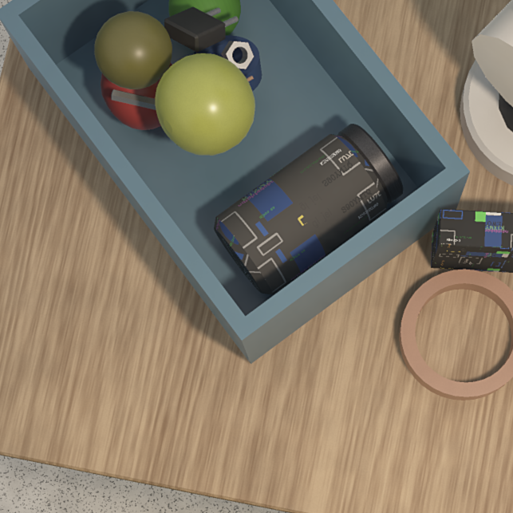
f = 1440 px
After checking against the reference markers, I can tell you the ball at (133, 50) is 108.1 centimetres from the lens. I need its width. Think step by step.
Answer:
Depth ≈ 108.1 cm (given)
Endpoints: (105, 22), (160, 78)
Span in pixels = √((160 - 105)² + (78 - 22)²) = 78 px
Actual span = depth · span in pixels / focal length = 108.1 · 78 / 1440 = 5.9 cm
